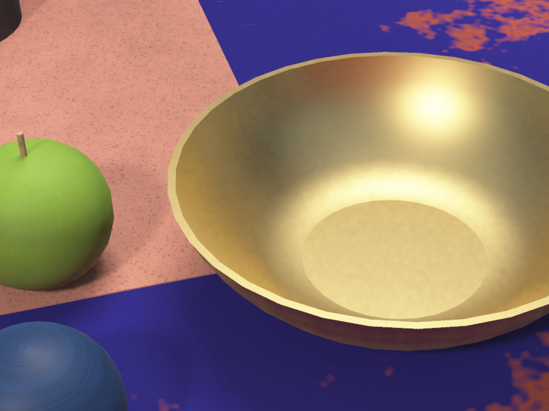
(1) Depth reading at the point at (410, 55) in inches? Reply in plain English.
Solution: 19.3 in from the camera.
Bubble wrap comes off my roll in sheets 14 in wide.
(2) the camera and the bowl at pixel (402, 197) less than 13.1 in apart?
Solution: Nope
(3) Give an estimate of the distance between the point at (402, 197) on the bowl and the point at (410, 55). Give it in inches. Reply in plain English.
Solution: The distance is about 2.5 in.
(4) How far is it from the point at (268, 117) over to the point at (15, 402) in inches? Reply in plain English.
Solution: The distance is about 7.6 in.
